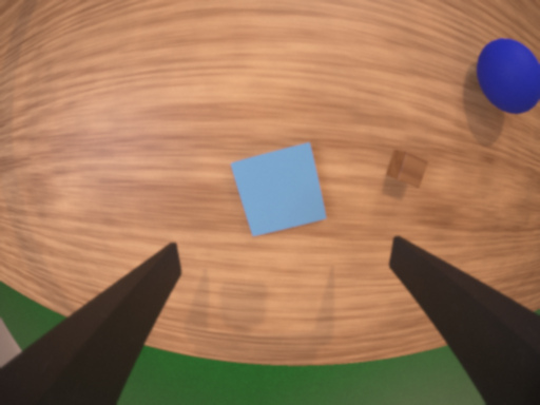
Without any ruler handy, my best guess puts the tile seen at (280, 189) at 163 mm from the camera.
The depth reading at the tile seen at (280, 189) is 169 mm.
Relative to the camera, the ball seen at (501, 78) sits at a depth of 101 mm.
